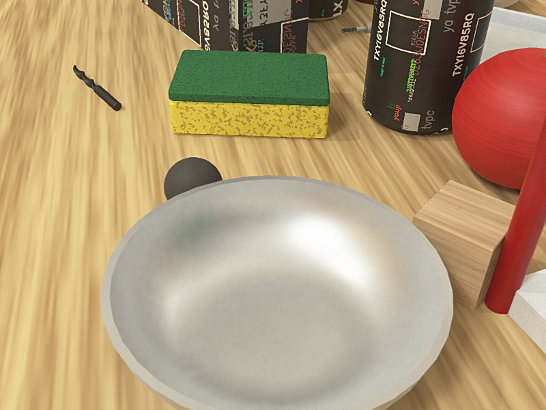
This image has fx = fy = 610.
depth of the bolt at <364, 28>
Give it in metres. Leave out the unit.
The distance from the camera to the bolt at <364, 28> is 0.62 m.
0.62

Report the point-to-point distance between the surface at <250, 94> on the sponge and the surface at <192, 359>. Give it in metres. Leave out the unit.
0.213

